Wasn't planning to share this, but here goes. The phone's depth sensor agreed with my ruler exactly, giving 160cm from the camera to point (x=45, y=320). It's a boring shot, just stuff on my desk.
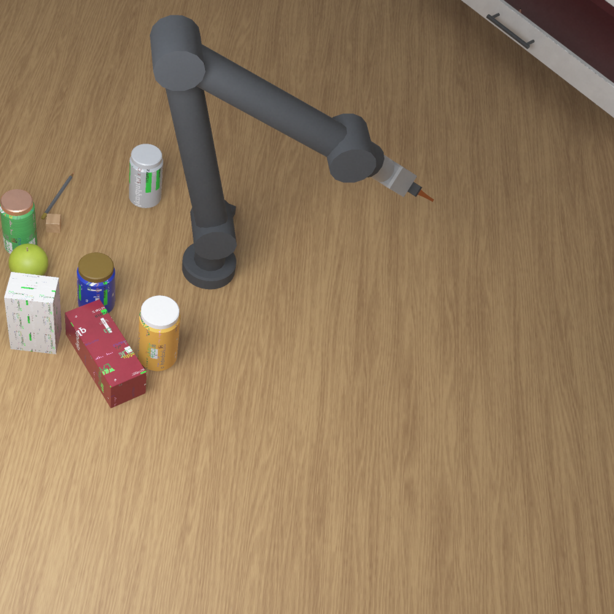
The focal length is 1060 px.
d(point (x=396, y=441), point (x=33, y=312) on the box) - 59cm.
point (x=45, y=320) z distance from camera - 160cm.
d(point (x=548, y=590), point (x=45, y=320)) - 85cm.
